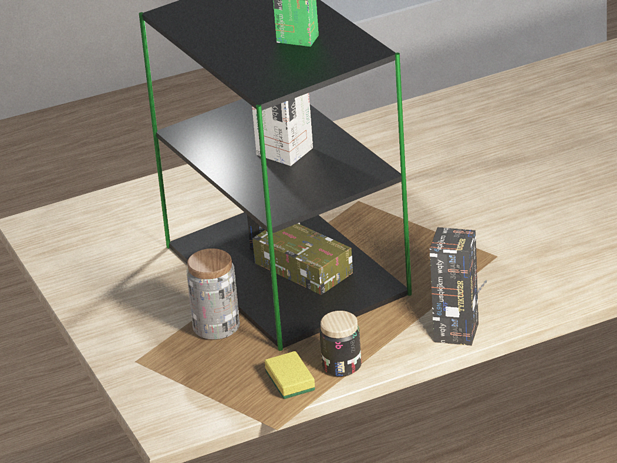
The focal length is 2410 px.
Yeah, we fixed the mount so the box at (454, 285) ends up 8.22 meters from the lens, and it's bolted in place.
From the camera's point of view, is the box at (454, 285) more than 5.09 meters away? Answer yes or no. yes
